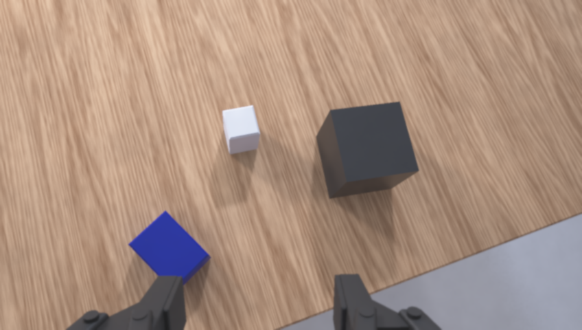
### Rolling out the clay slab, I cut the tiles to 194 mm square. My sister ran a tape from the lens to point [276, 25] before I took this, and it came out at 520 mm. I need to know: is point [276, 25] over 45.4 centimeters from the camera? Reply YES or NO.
YES

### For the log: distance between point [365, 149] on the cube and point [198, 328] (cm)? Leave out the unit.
24.2

